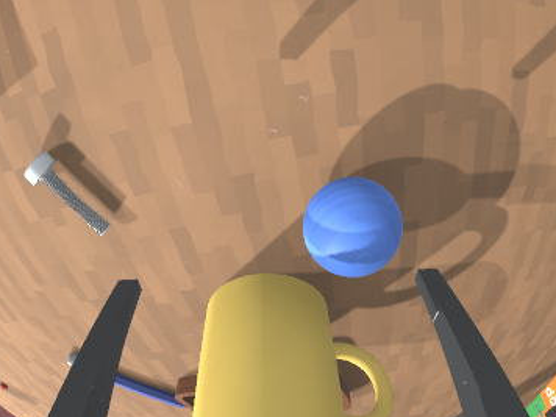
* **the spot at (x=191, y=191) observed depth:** 14.2 centimeters
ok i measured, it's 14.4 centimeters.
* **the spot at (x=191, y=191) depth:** 14.4 centimeters
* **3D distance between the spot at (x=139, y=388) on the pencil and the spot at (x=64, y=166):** 20 centimeters
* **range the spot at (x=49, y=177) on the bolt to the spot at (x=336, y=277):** 15.3 centimeters
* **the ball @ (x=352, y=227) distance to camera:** 11.2 centimeters
